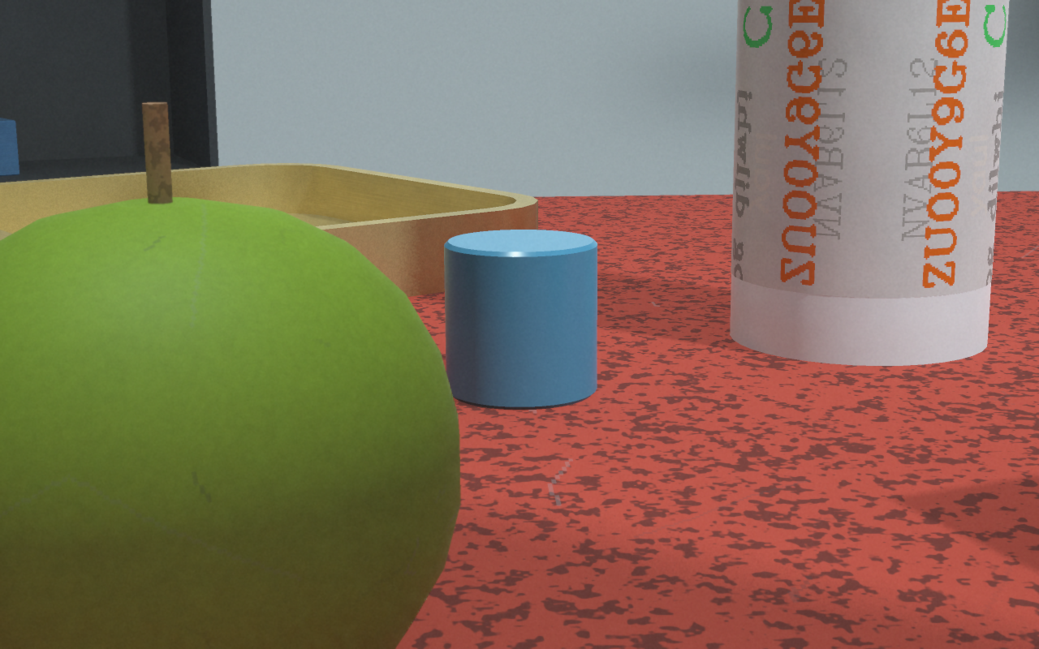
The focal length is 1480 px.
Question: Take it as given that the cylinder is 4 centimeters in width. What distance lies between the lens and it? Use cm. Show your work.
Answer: Physical size ≈ 4.0 cm (given)
Edges: (445, 319), (597, 319)
Size in pixels = 597 − 445 = 152 px
Depth = focal length × physical size / size in pixels = 1480 × 4.0 / 152 = 38.9 cm
